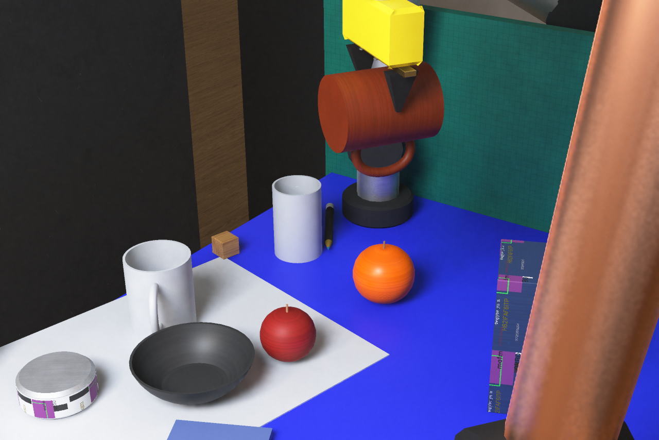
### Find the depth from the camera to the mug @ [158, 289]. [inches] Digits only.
44.6

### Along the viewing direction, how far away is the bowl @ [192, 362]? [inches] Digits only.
44.1

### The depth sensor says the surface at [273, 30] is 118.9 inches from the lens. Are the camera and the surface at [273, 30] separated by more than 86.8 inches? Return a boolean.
True

